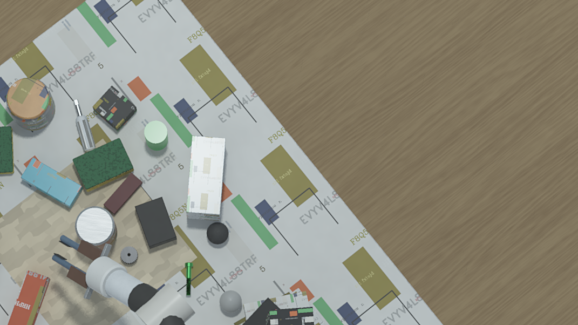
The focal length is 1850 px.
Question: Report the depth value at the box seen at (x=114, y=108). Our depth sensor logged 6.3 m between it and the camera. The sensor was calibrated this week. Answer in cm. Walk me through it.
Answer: Depth ≈ 630.0 cm (given)
There's nothing to calculate: the depth is 630.0 cm.
